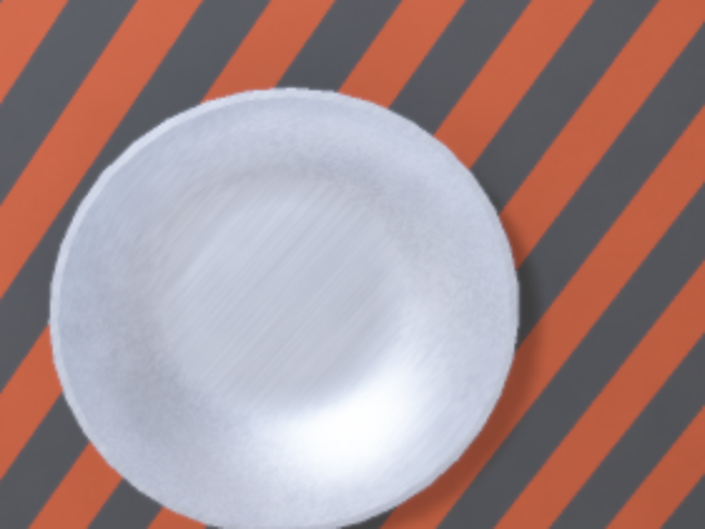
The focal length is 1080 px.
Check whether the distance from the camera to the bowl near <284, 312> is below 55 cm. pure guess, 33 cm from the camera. Yes
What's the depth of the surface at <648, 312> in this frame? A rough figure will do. 44 cm
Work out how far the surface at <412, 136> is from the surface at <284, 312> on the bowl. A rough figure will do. 9 cm
